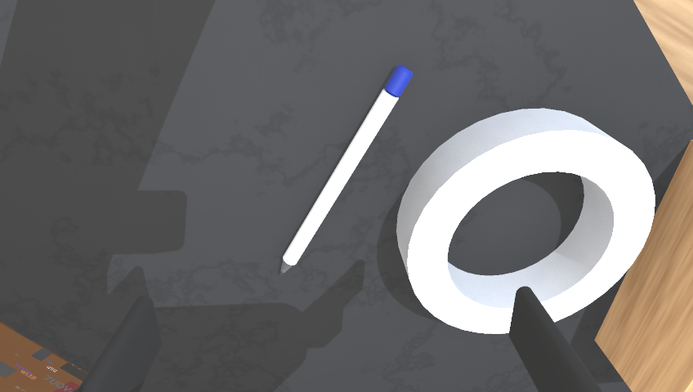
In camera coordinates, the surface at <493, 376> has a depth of 11.3 inches.
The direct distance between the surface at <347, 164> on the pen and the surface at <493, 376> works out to 7.3 inches.
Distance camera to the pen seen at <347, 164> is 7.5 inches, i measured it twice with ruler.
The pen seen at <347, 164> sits 7.5 inches from the camera.
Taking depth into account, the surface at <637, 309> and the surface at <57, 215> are 11.6 inches apart.
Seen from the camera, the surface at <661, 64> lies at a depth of 7.5 inches.
